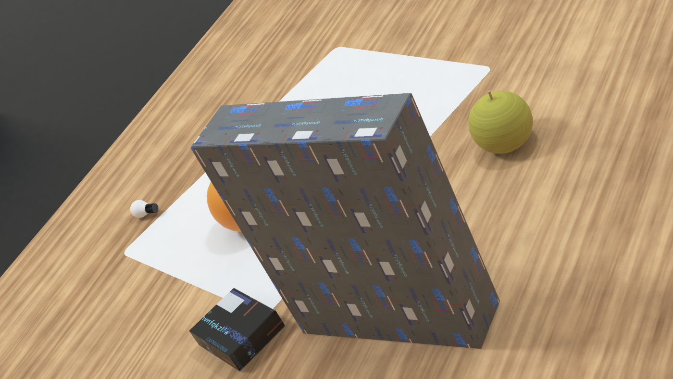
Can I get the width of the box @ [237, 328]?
0.068 m
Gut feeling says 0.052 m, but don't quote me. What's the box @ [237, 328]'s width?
0.068 m
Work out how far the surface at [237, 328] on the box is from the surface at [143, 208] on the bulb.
0.306 m
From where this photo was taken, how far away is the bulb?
1.226 m
